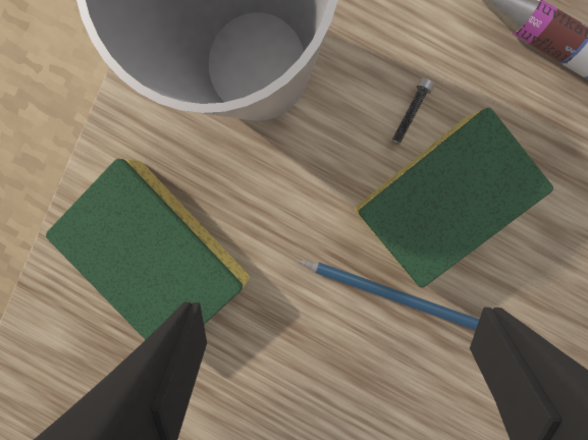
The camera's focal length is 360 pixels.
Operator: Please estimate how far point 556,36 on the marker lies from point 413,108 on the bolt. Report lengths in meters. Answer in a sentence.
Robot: Point 556,36 on the marker and point 413,108 on the bolt are 0.078m apart.
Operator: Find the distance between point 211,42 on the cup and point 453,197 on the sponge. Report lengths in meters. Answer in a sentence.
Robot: Point 211,42 on the cup and point 453,197 on the sponge are 0.164m apart.
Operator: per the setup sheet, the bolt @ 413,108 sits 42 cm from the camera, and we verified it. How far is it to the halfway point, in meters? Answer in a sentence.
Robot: That would be 0.21m.
